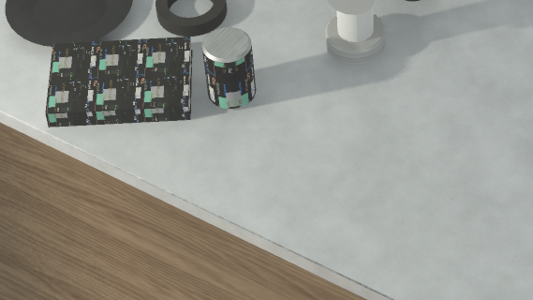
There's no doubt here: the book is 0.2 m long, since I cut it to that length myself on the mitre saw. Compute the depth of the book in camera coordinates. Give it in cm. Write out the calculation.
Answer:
Real size ≈ 20.0 cm (from the question)
Edges: (49, 85), (191, 78)
Size in pixels = √((191 − 49)² + (85 − 78)²) = 142 px
Focal length ≈ 1630 px
Depth = focal length × real size ÷ size in pixels = 1630 × 20.0 ÷ 142 = 229.6 cm
